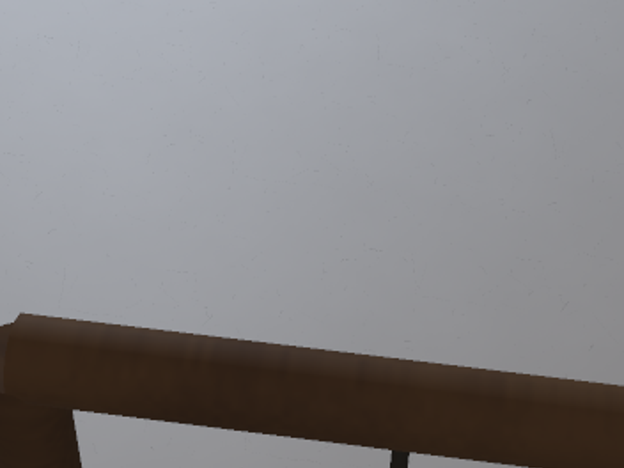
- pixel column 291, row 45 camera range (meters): 1.036
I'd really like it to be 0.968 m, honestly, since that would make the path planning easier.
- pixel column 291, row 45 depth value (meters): 1.036
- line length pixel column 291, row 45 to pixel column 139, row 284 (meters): 0.249
